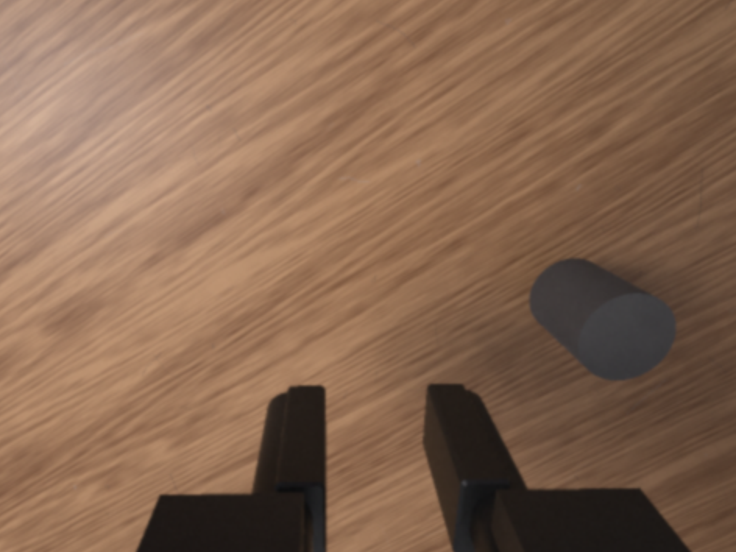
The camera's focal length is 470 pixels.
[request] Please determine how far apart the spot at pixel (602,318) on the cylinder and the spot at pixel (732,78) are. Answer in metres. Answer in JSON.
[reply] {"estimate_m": 0.081}
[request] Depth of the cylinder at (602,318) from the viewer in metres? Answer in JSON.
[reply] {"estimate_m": 0.129}
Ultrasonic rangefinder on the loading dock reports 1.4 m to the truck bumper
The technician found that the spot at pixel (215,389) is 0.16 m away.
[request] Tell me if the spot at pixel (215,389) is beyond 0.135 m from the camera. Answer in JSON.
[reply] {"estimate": true}
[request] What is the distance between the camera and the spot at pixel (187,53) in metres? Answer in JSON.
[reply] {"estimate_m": 0.126}
